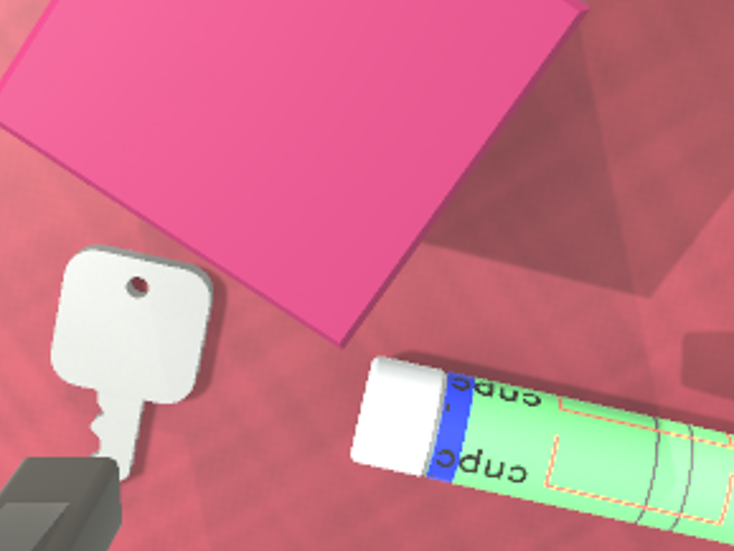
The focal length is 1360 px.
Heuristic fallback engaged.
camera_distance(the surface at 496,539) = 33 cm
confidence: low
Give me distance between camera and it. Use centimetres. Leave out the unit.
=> 26.1
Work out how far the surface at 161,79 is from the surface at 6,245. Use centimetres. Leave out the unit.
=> 8.3
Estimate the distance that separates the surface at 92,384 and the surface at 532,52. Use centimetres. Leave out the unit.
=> 11.7
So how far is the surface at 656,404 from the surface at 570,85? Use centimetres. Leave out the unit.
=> 6.2
